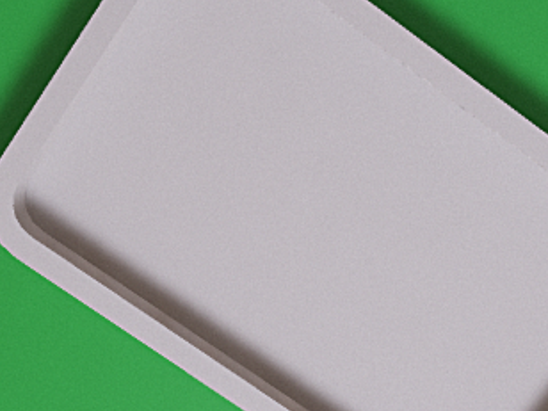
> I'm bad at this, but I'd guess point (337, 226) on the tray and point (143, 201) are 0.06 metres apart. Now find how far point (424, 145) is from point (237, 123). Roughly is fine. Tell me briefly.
Going straight from point (237, 123) to point (424, 145) covers 0.05 metres.
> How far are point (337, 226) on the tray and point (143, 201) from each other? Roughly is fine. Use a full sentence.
The direct distance between point (337, 226) on the tray and point (143, 201) works out to 0.05 metres.
